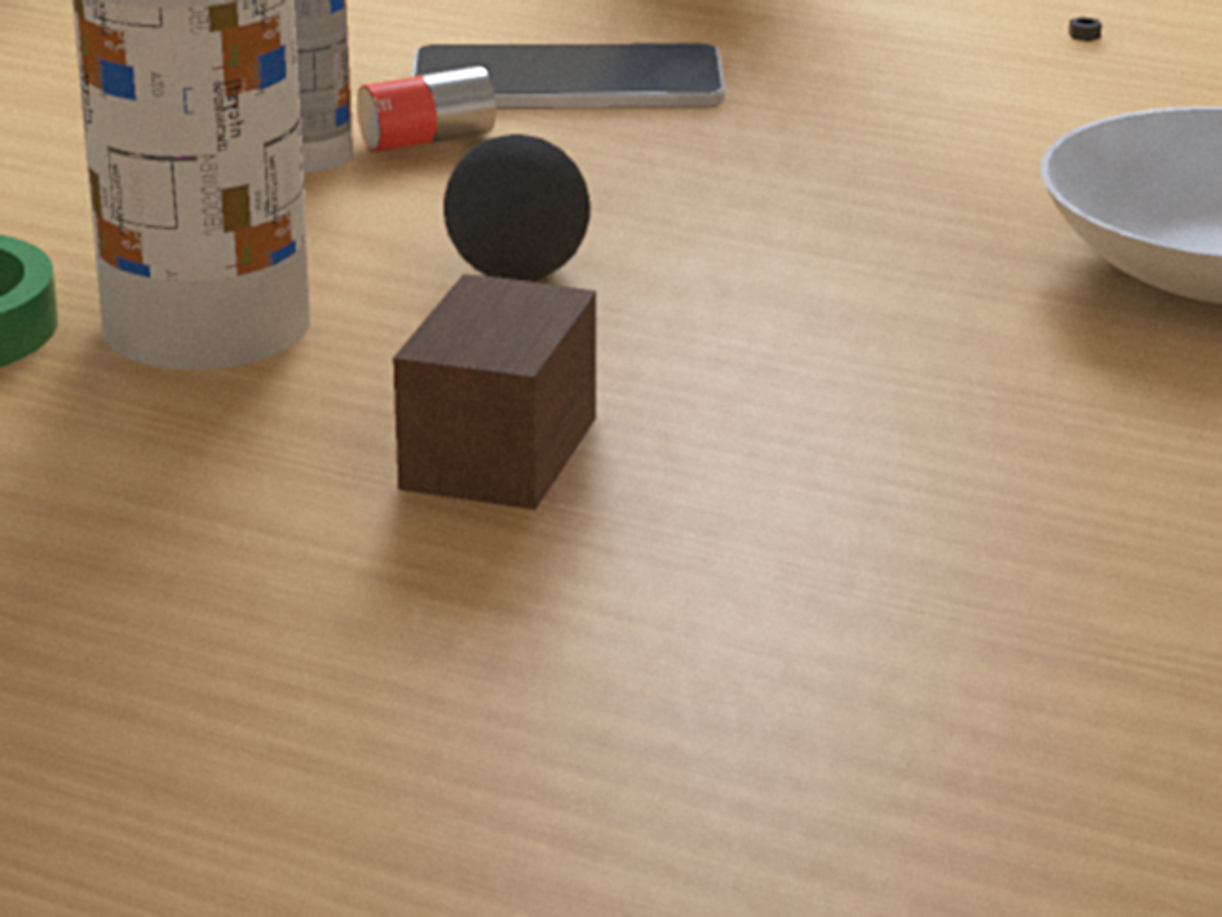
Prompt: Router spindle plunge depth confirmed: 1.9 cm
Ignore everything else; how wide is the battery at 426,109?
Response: 3.2 cm

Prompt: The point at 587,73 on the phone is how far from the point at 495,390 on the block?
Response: 44.8 cm

